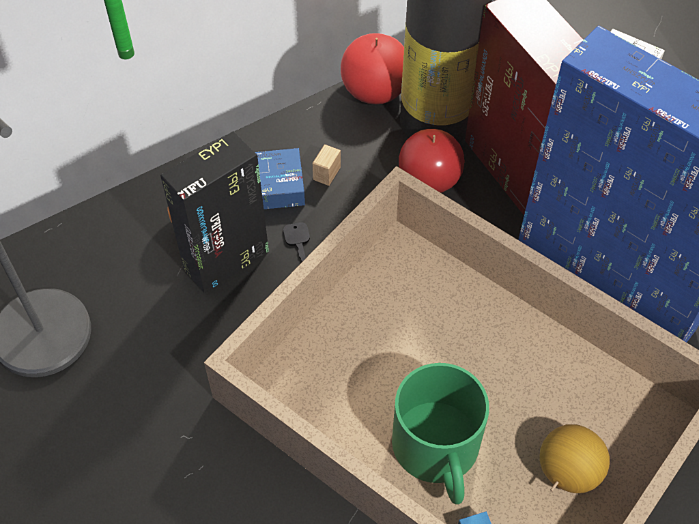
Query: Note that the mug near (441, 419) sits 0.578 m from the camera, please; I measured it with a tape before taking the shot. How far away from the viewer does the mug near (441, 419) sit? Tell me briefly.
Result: 0.578 m.
